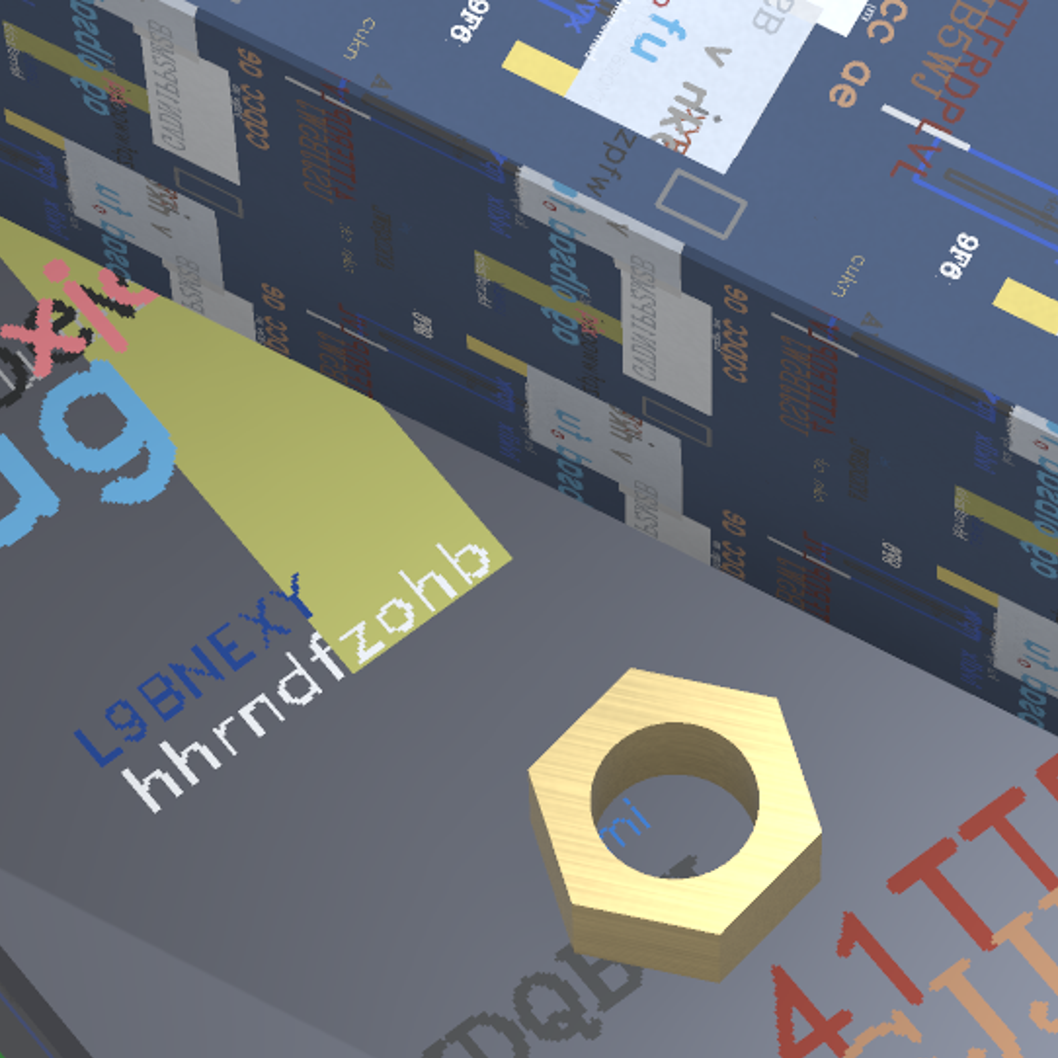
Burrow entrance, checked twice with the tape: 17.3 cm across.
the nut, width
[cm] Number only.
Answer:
2.7
